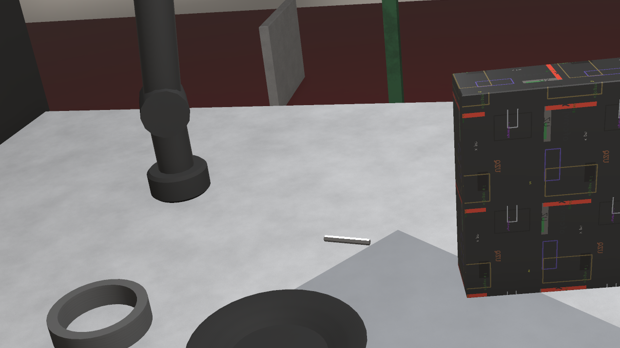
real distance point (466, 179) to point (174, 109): 40.6 centimetres
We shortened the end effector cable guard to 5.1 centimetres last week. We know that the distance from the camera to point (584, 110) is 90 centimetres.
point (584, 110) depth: 90 centimetres
